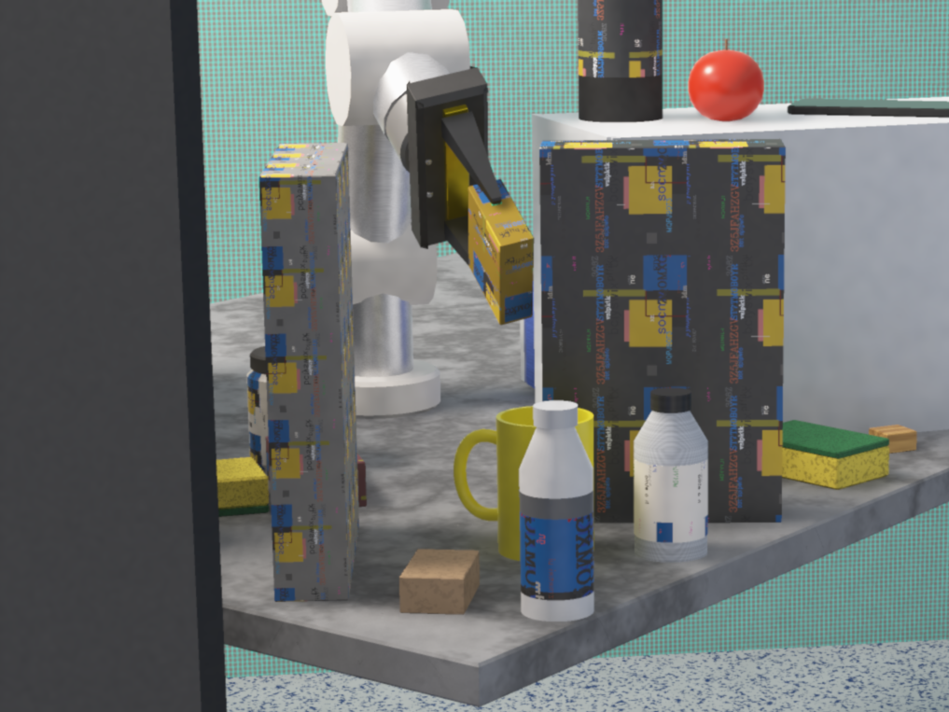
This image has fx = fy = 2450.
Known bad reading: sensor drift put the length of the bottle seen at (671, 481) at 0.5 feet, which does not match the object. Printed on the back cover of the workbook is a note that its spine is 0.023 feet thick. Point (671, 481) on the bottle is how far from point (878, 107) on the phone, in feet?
About 1.9 feet.
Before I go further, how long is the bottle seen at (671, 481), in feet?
About 0.4 feet.
